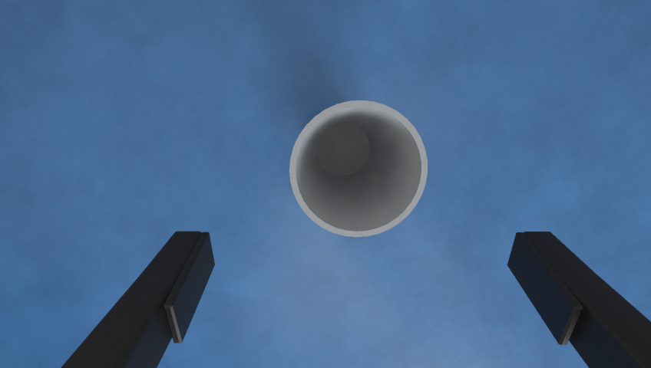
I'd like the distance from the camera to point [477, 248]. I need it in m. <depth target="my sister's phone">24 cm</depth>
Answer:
0.305 metres.
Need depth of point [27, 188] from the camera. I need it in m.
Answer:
0.286 metres.
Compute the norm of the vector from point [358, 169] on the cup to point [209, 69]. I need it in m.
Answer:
0.133 metres.
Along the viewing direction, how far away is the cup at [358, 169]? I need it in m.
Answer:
0.285 metres.
